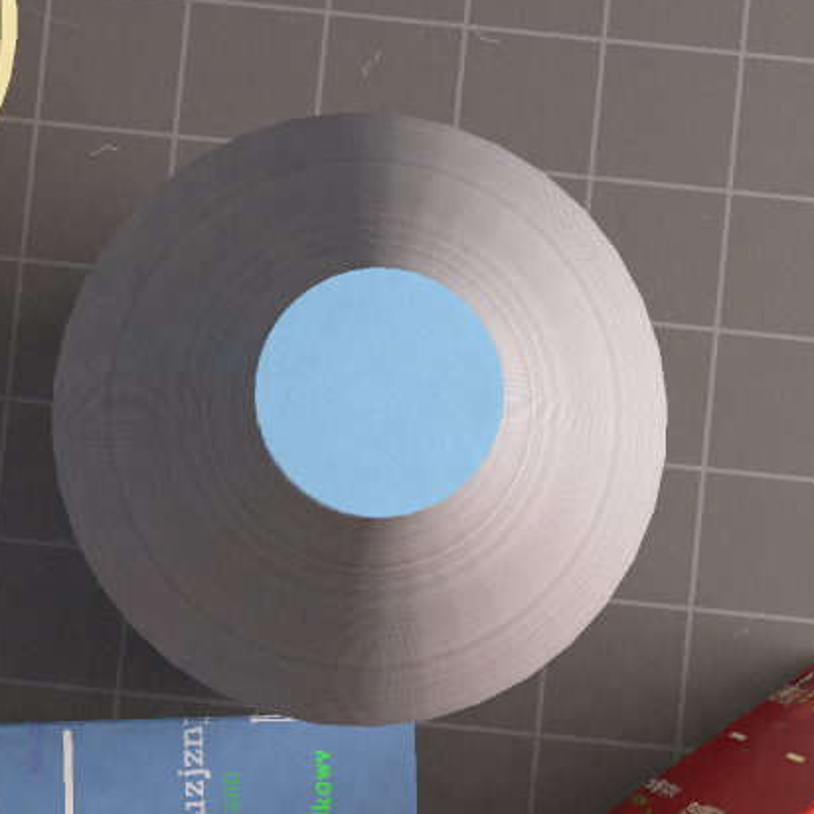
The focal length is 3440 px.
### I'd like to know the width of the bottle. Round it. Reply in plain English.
It's about 9 centimetres across.

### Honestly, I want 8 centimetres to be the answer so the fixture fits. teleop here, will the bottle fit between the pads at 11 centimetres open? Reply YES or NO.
YES

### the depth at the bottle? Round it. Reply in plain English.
Depth: 41 centimetres.

